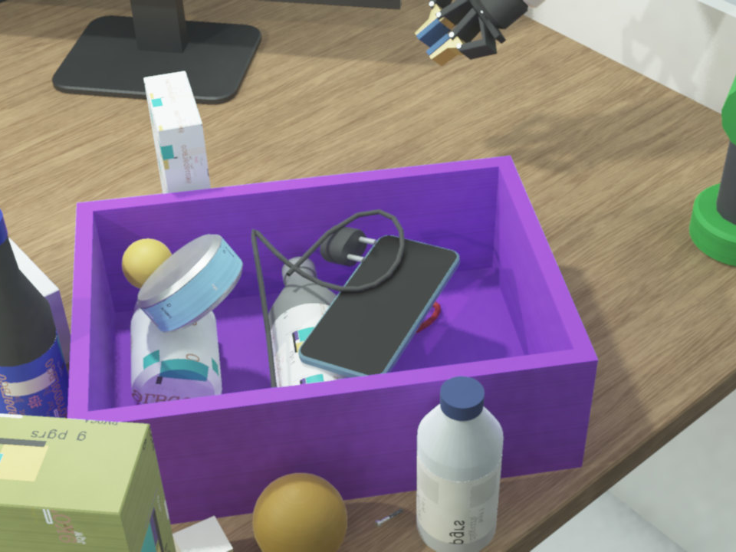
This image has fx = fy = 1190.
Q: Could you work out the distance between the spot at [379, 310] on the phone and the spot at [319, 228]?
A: ~13.5 centimetres
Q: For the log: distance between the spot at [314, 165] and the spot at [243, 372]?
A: ~31.1 centimetres
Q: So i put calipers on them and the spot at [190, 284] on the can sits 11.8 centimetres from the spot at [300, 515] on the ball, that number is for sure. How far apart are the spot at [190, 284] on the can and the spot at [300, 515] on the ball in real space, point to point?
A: 11.8 centimetres
